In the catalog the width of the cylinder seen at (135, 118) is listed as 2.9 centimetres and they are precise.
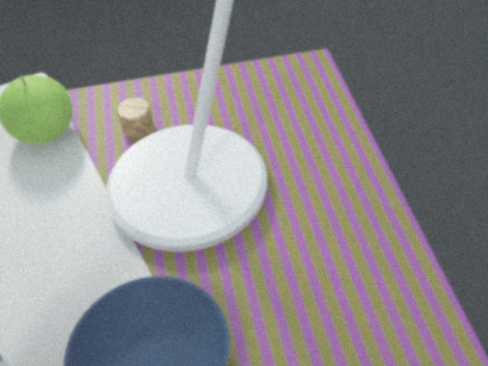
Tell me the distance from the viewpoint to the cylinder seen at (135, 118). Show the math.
Real span = 2.9 cm, as given
Endpoints: (121, 122), (151, 114)
Apparent span = sqrt((151 - 121)^2 + (122 - 114)^2) = 31 px
Focal length: about 570 px
Depth = focal length * real span / apparent span = 570 * 2.9 / 31 = 53.3 cm
